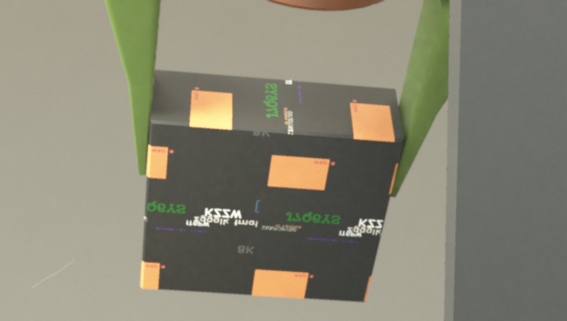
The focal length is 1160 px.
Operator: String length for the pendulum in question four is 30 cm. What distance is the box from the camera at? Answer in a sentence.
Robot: The box has a depth from the camera of 37.5 cm.
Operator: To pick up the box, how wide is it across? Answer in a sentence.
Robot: The width across the box works out to 7.9 cm.
